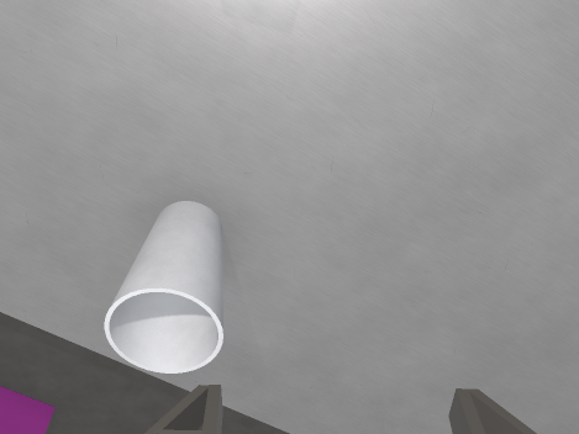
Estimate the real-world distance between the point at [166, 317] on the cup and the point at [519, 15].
30.8 cm
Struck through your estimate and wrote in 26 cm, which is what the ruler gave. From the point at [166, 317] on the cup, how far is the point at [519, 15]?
26 cm
